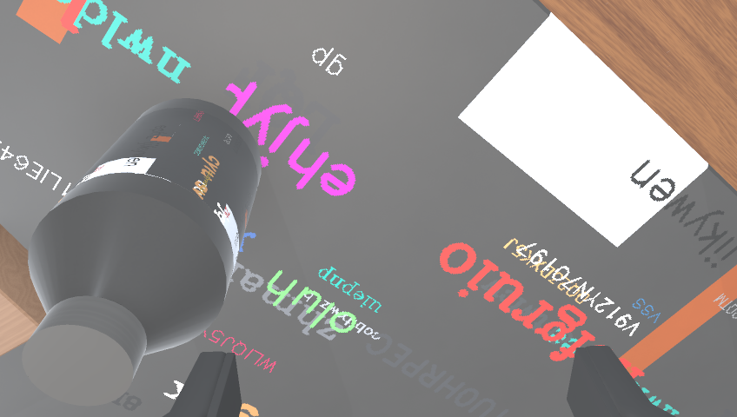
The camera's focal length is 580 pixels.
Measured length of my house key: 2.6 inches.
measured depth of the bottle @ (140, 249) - 7.1 inches
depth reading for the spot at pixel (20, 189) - 11.6 inches
